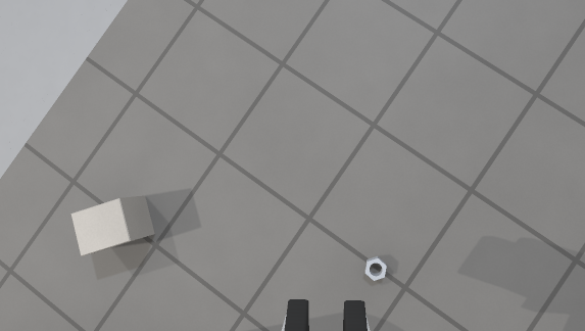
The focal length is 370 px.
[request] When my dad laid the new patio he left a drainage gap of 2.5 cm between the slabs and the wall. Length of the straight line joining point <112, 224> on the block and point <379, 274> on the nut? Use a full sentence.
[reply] The segment joining point <112, 224> on the block and point <379, 274> on the nut has a length of 13 cm.
